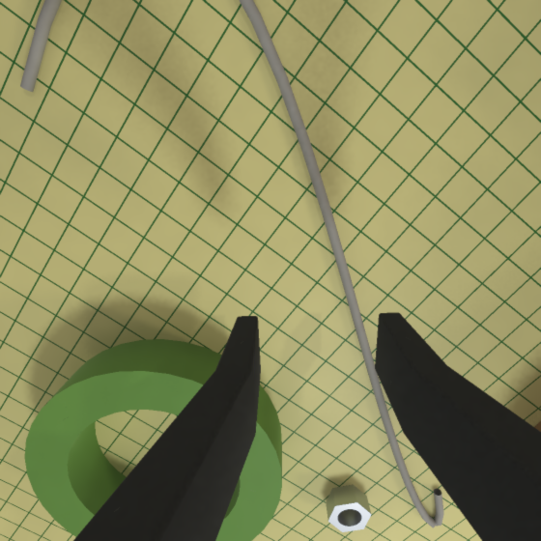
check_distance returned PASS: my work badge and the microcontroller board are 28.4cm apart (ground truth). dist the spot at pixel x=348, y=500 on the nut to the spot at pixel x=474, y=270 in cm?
12.8 centimetres

